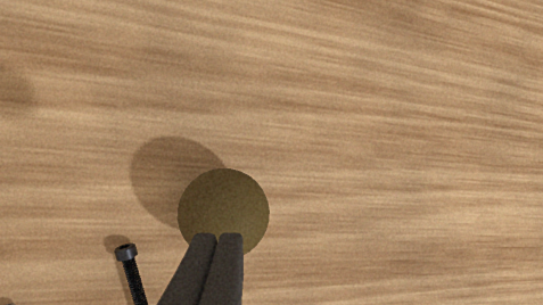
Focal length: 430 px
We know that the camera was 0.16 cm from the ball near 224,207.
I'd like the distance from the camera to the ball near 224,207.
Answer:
0.16 cm can't be right. It looks like about 16.8 cm.
